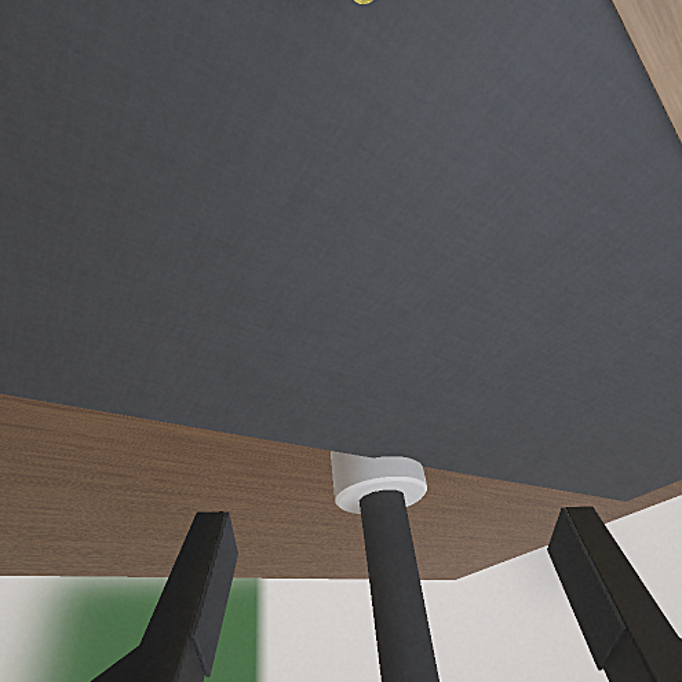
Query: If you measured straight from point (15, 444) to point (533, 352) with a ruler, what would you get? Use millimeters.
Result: The distance is about 2347 millimeters.
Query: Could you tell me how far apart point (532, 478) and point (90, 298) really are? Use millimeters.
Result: My estimate is 466 millimeters.
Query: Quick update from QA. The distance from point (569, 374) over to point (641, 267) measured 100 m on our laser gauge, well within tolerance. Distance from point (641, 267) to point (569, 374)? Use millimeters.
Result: It looks closer to 104 millimeters, so I'd double-check that 100 m.
